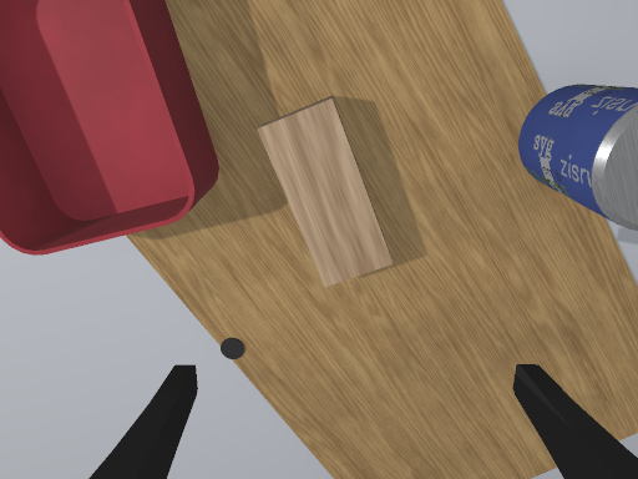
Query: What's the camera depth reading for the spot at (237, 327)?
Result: About 404 mm
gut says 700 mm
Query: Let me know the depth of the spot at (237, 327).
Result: About 404 mm
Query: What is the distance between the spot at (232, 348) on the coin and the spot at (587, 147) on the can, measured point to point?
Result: About 313 mm
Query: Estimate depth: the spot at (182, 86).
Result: About 309 mm
